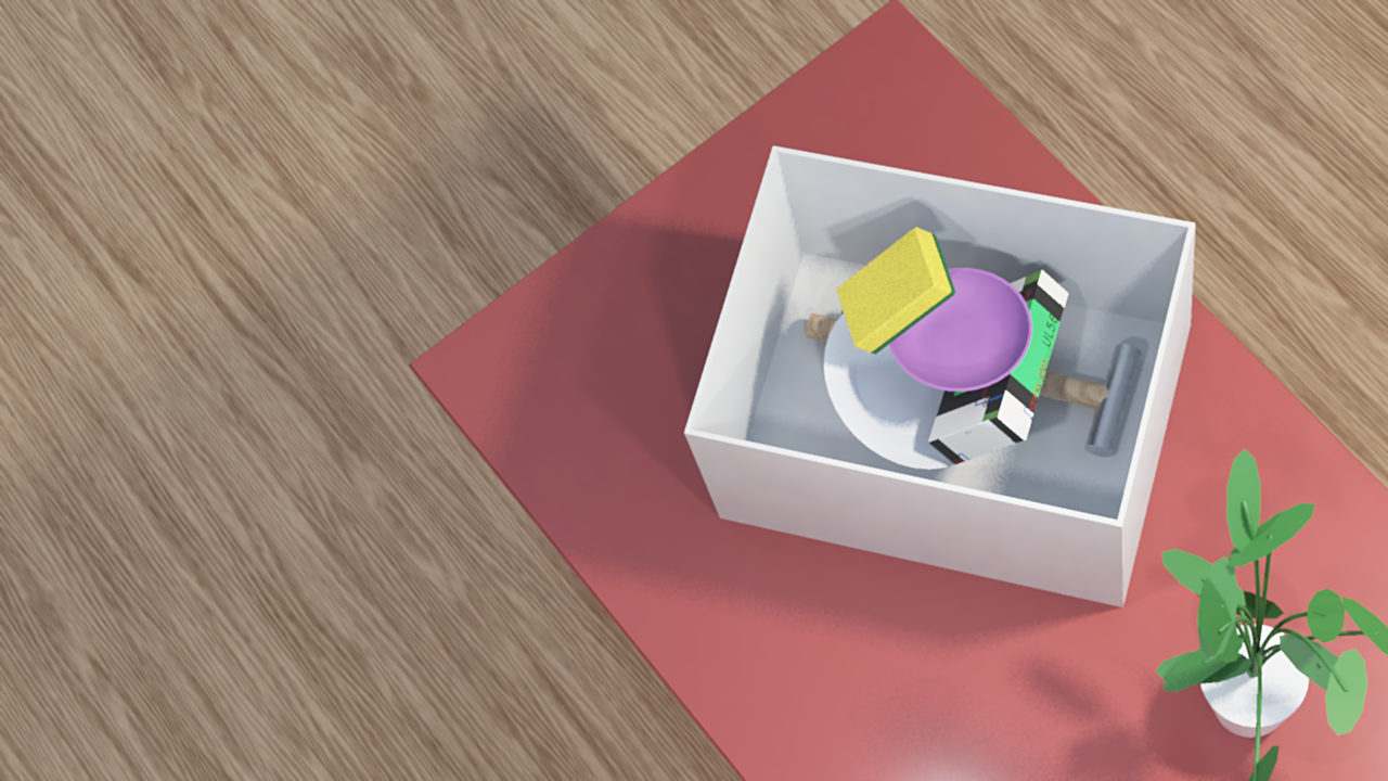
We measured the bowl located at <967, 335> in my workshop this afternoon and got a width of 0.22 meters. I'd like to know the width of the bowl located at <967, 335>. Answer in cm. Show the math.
Real span: about 22.0 cm (given)
Answer: 22.0 cm
